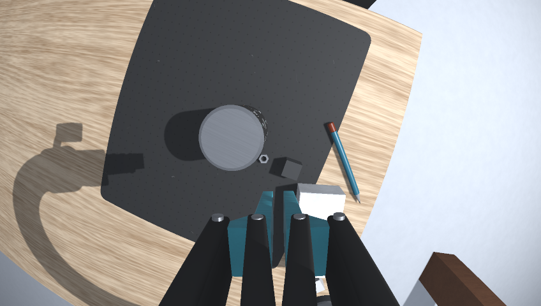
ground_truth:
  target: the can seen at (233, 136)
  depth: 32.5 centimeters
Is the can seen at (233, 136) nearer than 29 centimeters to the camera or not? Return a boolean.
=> false
